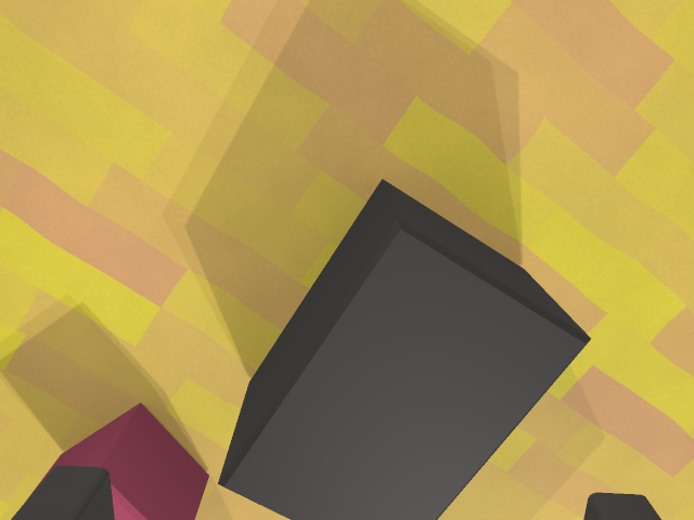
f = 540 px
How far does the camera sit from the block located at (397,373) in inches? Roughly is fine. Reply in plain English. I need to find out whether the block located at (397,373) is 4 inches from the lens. Depth: 5 inches.
